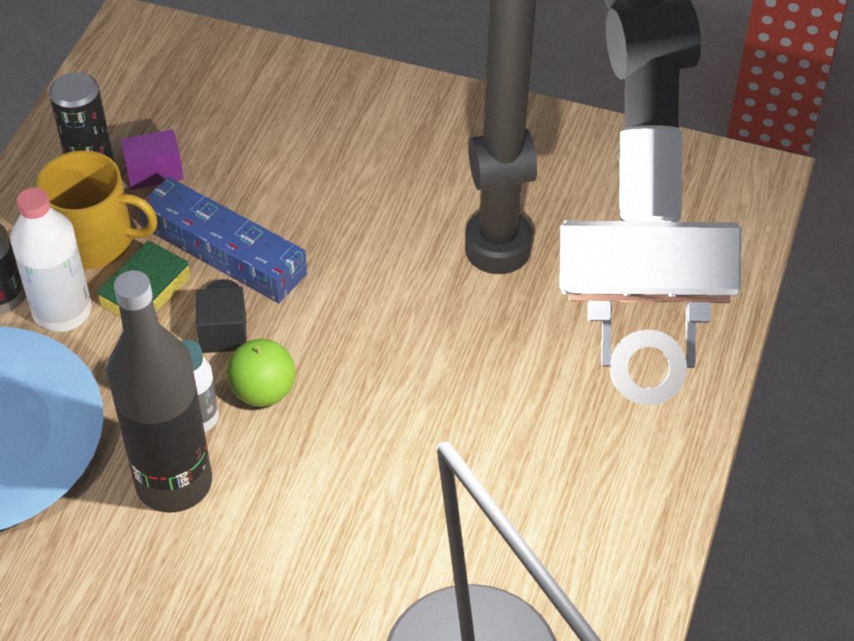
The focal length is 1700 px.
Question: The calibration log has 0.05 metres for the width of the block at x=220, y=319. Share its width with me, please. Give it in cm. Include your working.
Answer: Physical size: about 5.0 cm (given)
So the width is 5.0 cm.
